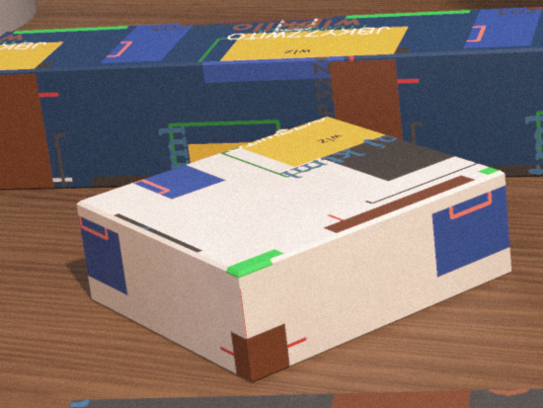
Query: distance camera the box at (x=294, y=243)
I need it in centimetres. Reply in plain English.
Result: I'd say 41.9 centimeters.
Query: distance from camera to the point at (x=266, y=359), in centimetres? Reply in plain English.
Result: About 41.7 centimeters.
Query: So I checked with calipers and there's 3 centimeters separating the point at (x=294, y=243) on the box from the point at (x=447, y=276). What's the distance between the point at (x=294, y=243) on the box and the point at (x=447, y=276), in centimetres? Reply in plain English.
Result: It comes to 3 centimeters.
